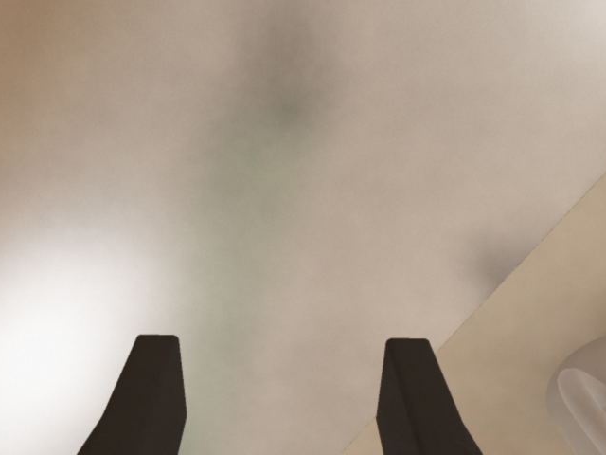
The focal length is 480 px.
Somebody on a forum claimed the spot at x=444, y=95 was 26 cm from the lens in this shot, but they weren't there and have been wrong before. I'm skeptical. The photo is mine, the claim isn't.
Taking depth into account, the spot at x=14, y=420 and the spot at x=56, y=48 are 20.3 cm apart.
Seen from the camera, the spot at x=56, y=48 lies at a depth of 18.3 cm.
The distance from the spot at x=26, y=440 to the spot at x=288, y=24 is 26.4 cm.
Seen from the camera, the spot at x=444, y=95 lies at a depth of 19.6 cm.
